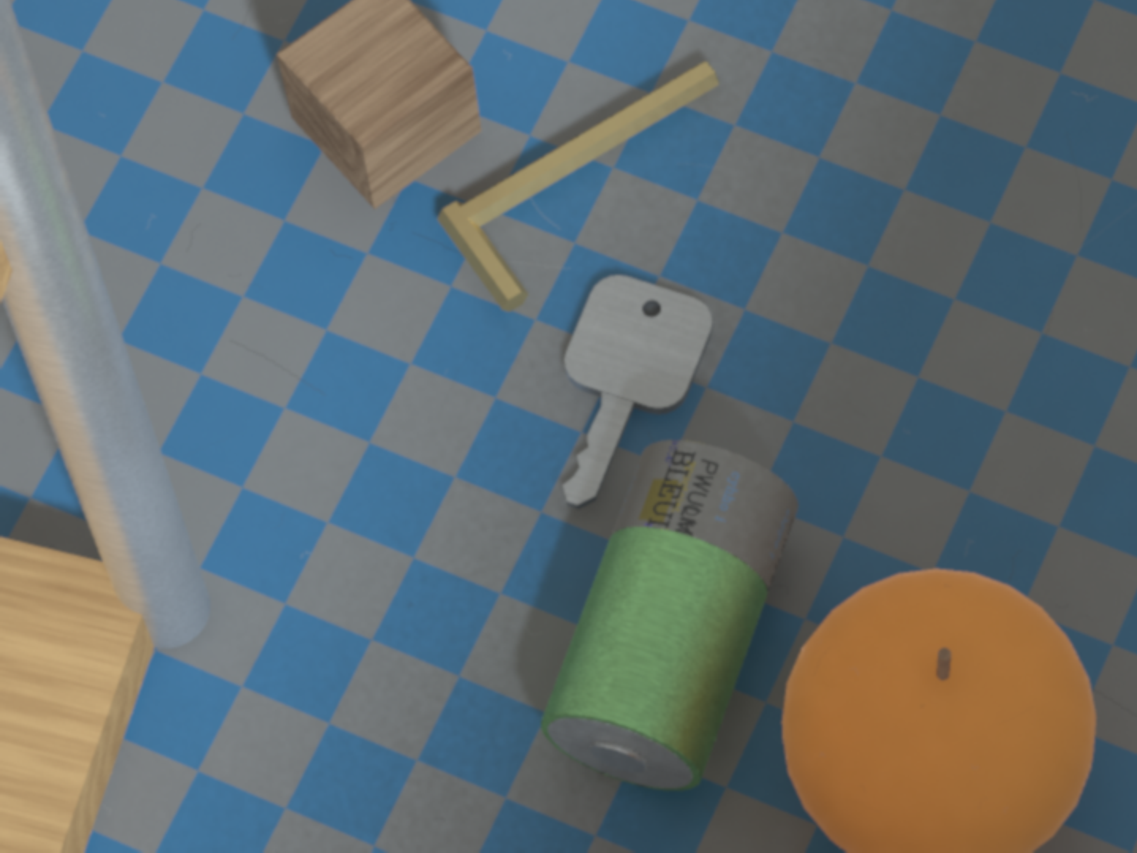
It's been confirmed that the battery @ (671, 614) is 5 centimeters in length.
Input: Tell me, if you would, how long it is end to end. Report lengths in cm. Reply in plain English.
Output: 5 centimeters end to end.
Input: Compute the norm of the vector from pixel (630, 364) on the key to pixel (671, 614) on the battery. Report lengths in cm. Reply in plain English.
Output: I get 5 centimeters.
